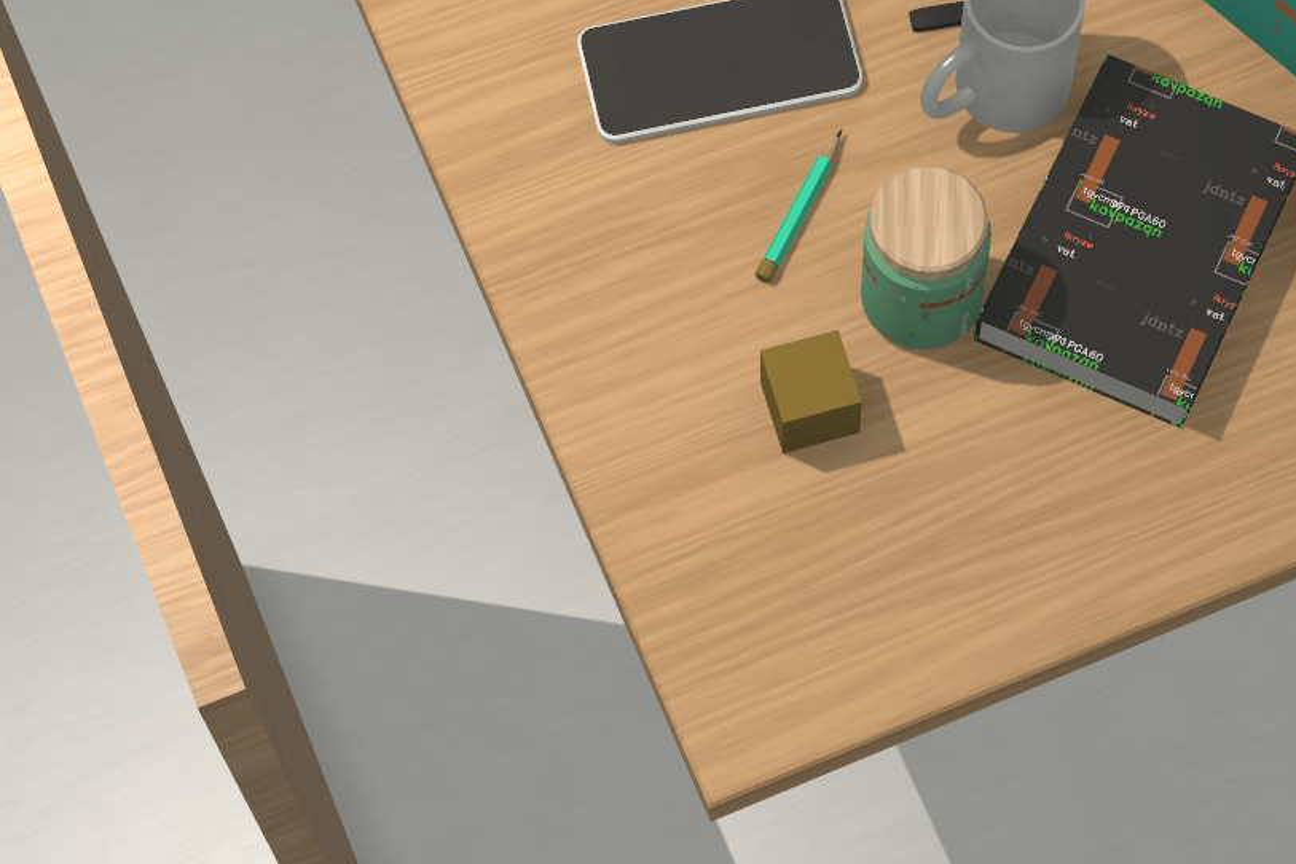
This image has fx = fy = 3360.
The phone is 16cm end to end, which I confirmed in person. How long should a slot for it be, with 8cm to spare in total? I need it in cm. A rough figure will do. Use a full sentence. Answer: Going by the figure you gave, it's 24cm.
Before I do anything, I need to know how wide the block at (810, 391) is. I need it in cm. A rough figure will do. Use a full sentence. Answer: The block at (810, 391) has a width of 5cm.
